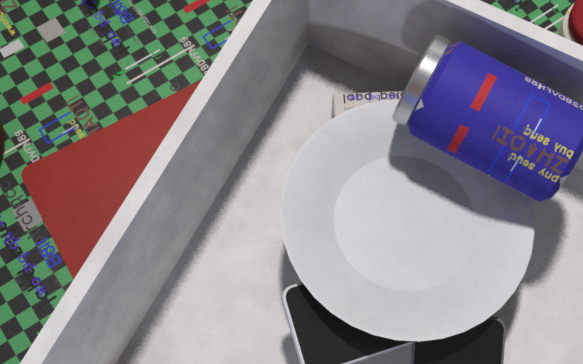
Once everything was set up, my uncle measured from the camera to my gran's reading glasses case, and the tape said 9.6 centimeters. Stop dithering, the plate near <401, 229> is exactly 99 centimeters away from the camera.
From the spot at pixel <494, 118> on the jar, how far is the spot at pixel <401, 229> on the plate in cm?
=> Straight line: 17 centimeters.
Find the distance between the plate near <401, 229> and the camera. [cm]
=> It's 99 centimeters.
